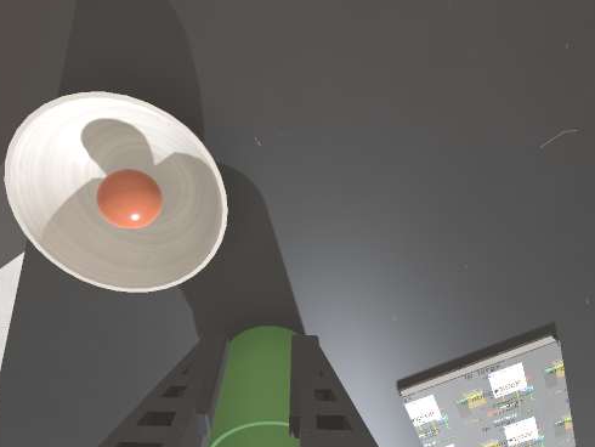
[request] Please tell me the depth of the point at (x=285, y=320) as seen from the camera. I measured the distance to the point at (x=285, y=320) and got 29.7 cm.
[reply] 29.7 cm
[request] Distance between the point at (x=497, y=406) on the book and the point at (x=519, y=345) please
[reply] 7.7 cm
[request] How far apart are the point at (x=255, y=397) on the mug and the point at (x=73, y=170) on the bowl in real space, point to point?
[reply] 20.1 cm
